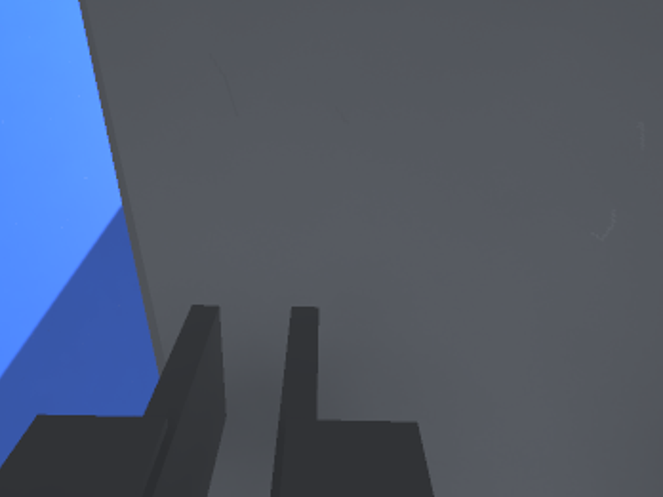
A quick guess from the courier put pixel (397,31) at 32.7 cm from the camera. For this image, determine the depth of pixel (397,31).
13.5 cm

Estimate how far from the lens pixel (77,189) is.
81.7 cm

